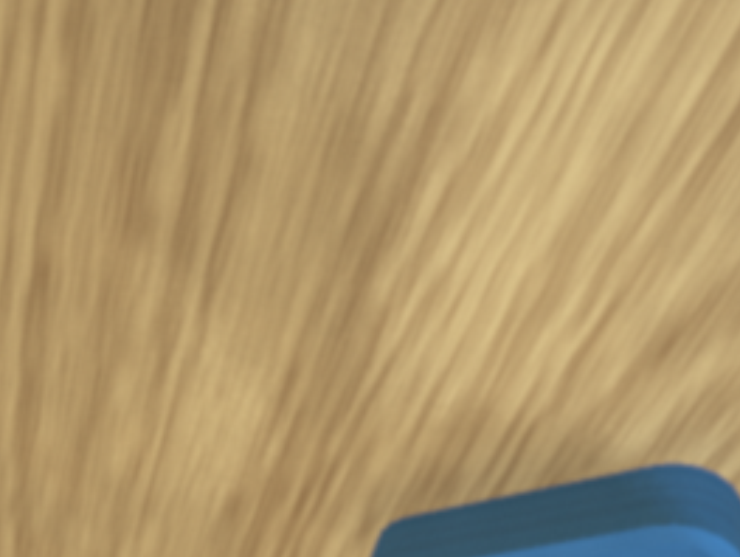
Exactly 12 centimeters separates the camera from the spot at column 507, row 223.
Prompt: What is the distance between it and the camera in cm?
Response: 12 centimeters

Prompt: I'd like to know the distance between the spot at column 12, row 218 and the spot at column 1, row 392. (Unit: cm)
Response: 3 centimeters

